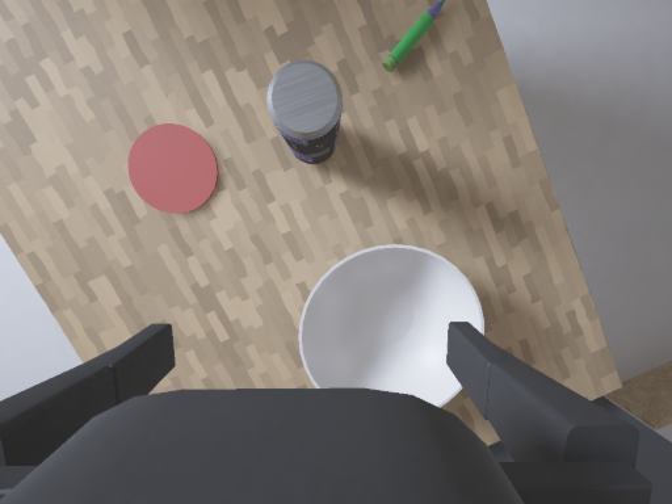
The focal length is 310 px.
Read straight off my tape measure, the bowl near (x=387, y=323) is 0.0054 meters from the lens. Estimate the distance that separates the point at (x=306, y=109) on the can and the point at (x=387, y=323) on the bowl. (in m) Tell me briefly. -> roughly 0.258 meters
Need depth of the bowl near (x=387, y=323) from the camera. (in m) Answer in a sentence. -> That 0.0054 meters doesn't fit this picture. I'd estimate 0.374 meters.
